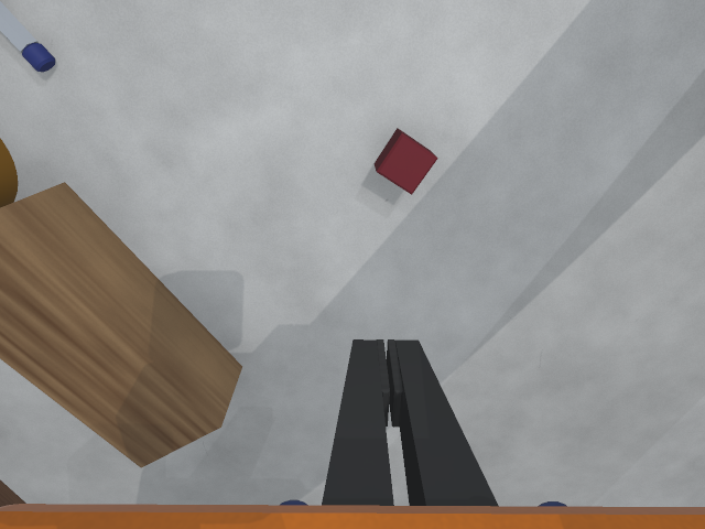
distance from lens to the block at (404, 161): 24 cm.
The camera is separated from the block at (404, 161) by 24 cm.
